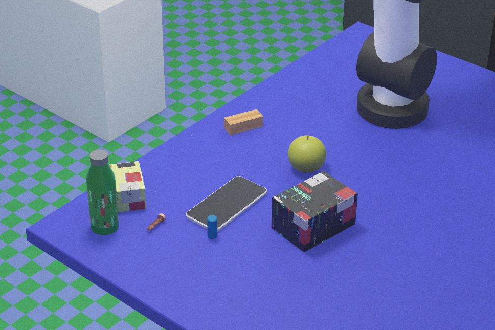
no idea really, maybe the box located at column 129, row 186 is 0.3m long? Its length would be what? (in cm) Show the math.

Distance ≈ 188.9 cm
Endpoints: (124, 162), (133, 210)
Size in the image = sqrt((133 - 124)^2 + (210 - 162)^2) = 49 px
Focal length ≈ 1060 px
Real size = distance * size in the image / focal length = 188.9 * 49 / 1060 = 8.7 cm
